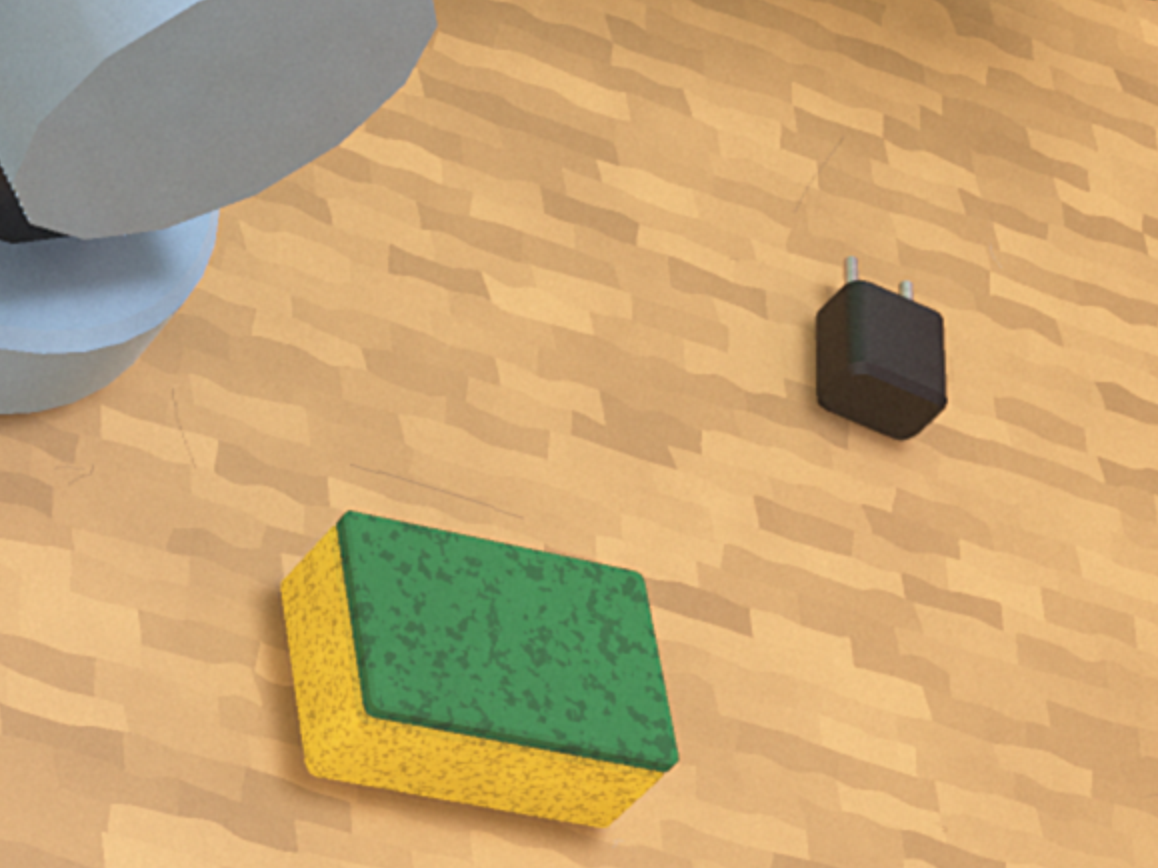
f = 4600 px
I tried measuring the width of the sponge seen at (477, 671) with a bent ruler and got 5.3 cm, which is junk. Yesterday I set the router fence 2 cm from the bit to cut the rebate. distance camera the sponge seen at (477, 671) 112.1 cm
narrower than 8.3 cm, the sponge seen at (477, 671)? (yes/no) yes
